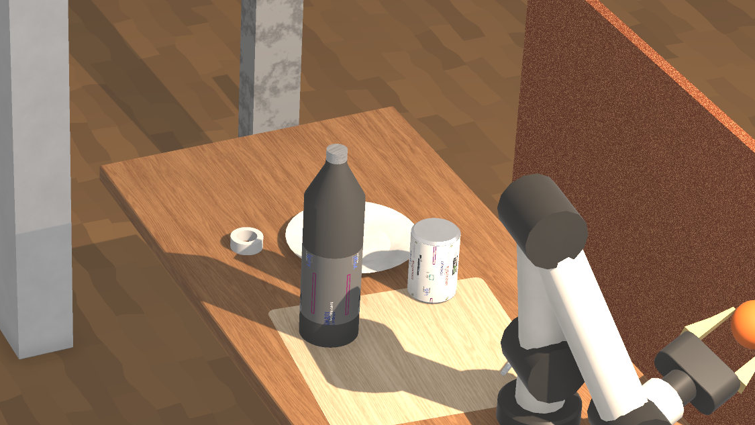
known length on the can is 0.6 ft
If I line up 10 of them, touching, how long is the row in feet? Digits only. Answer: 6
